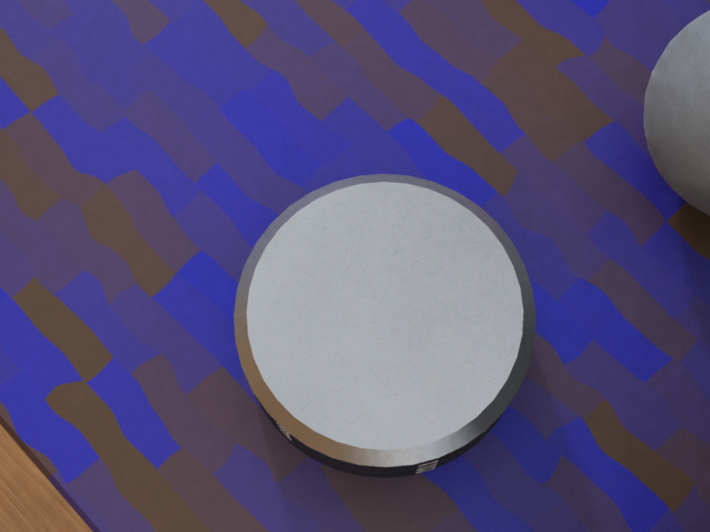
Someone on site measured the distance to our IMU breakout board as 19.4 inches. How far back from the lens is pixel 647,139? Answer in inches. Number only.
13.8
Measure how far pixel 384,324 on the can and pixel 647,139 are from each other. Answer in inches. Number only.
3.9
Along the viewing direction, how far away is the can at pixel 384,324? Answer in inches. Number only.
12.9
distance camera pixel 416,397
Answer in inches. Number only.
12.6
